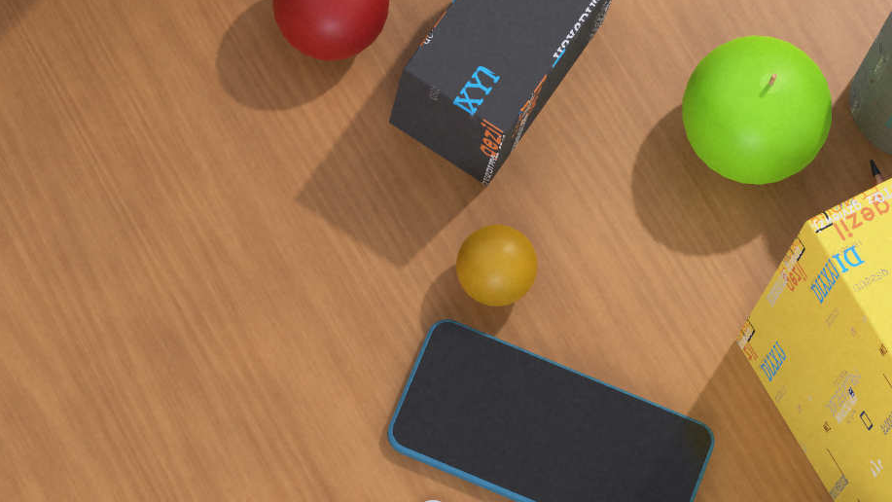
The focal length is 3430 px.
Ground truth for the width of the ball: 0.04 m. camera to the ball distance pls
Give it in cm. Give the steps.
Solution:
Actual size: about 4.0 cm, as given
Opposite edges: (456, 265), (537, 265)
Size in pixels = 537 - 456 = 81 px
Depth = focal length * actual size / size in pixels = 3430 * 4.0 / 81 = 169.4 cm
